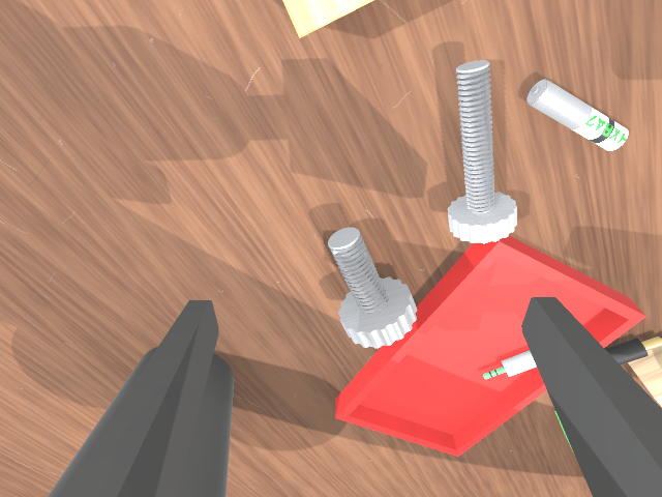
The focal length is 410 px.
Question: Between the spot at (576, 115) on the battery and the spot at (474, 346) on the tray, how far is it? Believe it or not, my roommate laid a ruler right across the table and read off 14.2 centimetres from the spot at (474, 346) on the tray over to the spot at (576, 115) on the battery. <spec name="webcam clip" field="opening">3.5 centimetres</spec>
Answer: 14.2 centimetres

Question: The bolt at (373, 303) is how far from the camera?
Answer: 19.6 centimetres

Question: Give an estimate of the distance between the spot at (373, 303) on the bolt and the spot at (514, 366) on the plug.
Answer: 11.2 centimetres

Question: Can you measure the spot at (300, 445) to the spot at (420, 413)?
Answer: 9.9 centimetres

